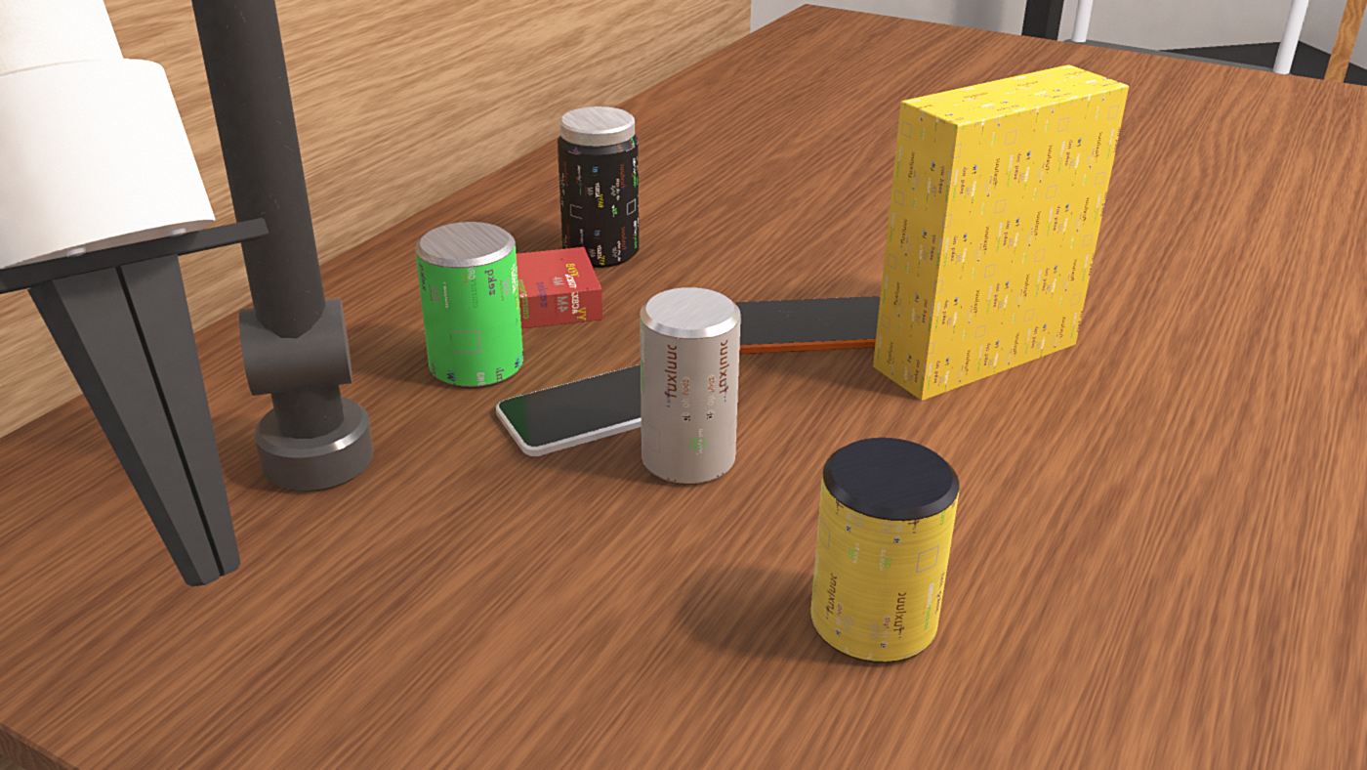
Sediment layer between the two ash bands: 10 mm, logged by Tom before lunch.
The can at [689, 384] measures 64 mm across.
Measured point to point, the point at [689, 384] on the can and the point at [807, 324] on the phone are 250 mm apart.
